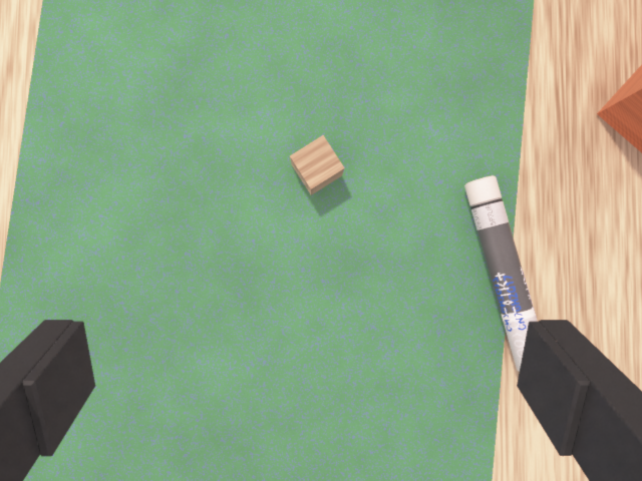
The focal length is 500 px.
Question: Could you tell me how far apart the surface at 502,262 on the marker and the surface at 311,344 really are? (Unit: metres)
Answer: roughly 0.124 meters

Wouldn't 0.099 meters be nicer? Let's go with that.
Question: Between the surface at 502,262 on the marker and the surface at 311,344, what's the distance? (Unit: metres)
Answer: roughly 0.124 meters

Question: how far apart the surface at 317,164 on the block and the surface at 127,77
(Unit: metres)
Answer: roughly 0.138 meters

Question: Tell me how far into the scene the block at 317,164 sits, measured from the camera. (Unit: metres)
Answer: roughly 0.292 meters

